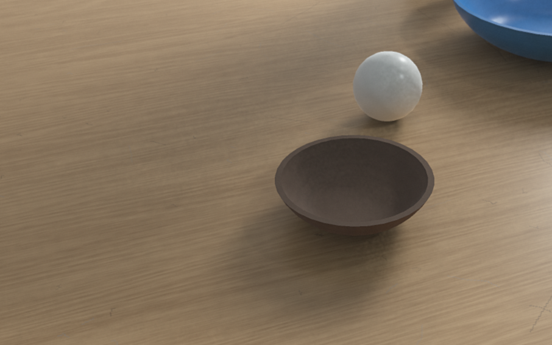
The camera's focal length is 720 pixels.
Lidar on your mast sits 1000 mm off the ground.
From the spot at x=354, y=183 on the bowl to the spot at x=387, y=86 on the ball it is 65 mm.
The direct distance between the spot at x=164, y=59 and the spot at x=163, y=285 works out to 230 mm.
